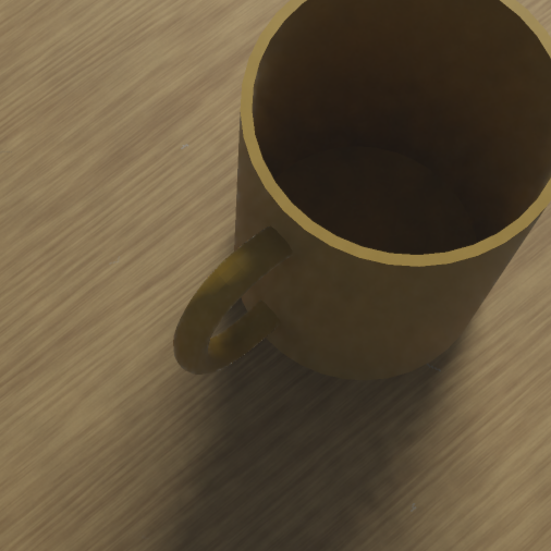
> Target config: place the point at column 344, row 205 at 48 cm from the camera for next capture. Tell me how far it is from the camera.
43.5 cm
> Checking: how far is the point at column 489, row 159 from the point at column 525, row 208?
4.3 cm
